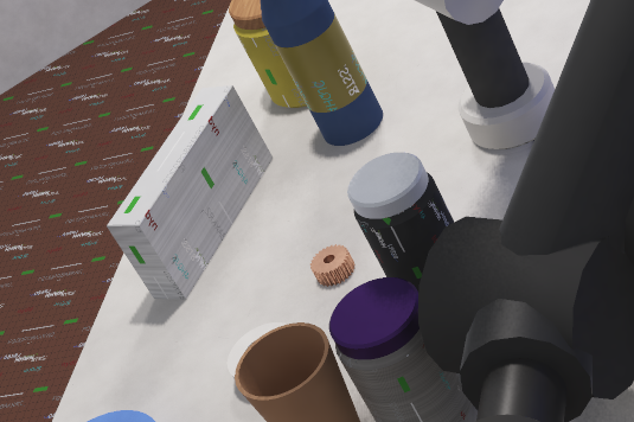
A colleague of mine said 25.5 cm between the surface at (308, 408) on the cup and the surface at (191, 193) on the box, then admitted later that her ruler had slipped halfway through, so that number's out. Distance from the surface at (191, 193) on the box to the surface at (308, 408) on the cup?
Roughly 33.3 cm
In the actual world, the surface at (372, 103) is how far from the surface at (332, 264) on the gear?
Roughly 20.4 cm
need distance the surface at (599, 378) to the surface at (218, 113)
Roughly 53.1 cm
